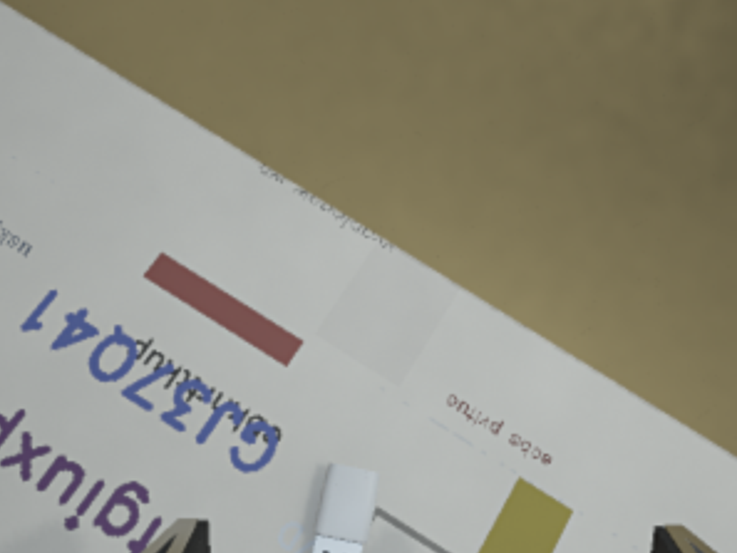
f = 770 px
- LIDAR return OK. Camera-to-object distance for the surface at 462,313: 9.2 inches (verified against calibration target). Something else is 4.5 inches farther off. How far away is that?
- That would be 13.7 inches.
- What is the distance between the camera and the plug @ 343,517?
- The distance from the camera to the plug @ 343,517 is 8 inches.
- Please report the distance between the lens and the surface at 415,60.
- Relative to the camera, the surface at 415,60 sits at a depth of 43 inches.
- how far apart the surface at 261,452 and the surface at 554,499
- The surface at 261,452 and the surface at 554,499 are 3.3 inches apart.
